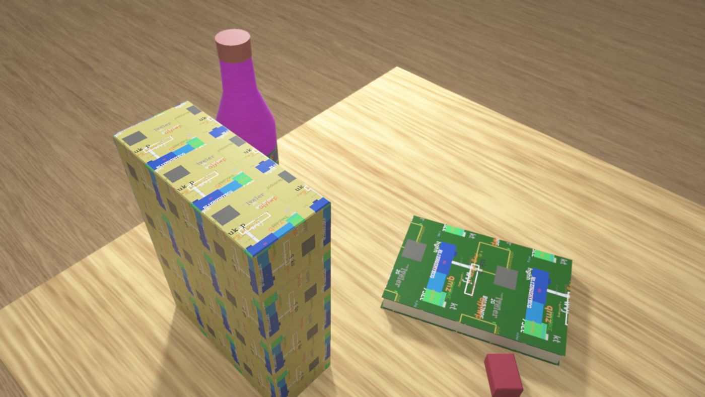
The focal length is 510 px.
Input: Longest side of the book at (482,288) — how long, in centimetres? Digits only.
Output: 17.8
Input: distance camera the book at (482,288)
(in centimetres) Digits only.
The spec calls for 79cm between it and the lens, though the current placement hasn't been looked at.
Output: 52
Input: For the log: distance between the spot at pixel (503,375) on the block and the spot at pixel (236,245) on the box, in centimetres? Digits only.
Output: 28.9
